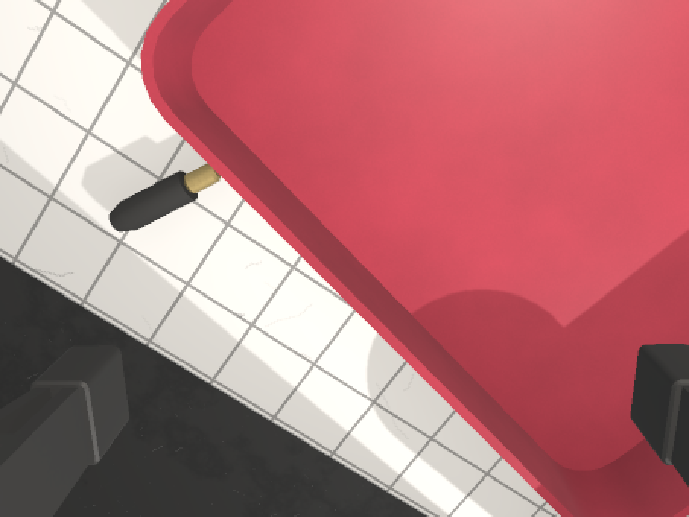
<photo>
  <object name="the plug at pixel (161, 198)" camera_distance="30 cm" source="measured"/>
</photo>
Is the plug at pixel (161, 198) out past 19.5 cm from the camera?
Yep
